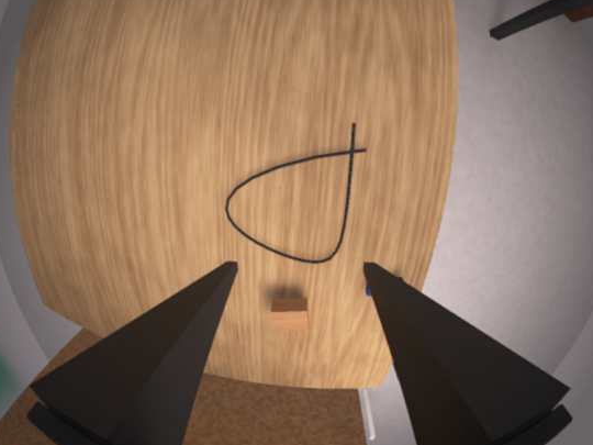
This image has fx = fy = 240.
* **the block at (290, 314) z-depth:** 293 millimeters.
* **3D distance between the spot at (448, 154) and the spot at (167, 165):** 347 millimeters.
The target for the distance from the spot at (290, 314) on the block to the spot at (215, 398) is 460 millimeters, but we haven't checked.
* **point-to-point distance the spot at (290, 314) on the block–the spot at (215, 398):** 423 millimeters.
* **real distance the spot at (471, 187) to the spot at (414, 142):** 1237 millimeters.
